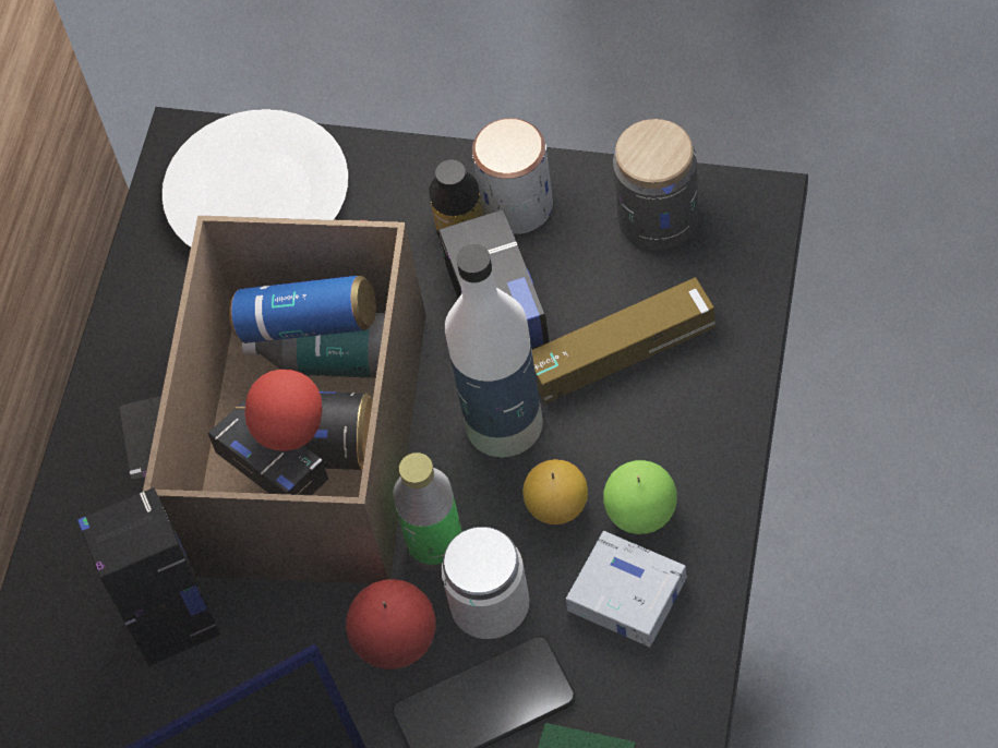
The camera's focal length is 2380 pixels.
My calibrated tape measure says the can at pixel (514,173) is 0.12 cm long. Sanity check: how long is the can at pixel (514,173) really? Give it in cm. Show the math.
0.12 cm can't be right, so I'll go by the picture.
Depth: about 242.3 cm
Edges: (505, 118), (519, 233)
Size in the image = sqrt((519 - 505)^2 + (233 - 118)^2) = 116 px
Physical size = depth * size in the image / focal length = 242.3 * 116 / 2380 = 11.8 cm
